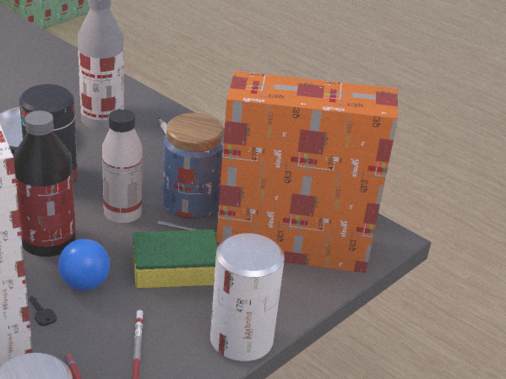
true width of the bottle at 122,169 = 4.6 centimeters
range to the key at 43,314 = 98.6 centimeters
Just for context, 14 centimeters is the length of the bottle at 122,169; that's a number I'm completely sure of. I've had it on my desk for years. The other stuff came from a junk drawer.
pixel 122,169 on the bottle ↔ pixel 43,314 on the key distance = 19.9 centimeters
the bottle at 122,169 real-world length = 14 centimeters
